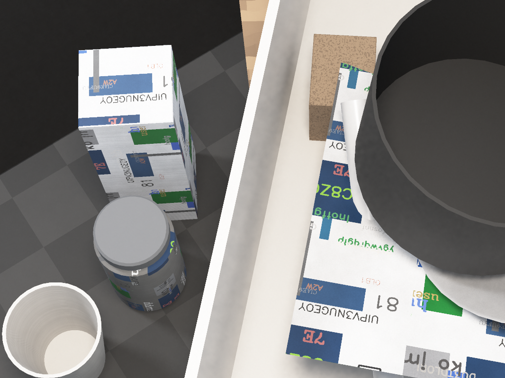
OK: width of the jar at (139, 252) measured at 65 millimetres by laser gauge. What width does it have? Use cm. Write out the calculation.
Actual span = 6.5 cm (your figure)
No estimate is needed, so the answer is 6.5 cm.
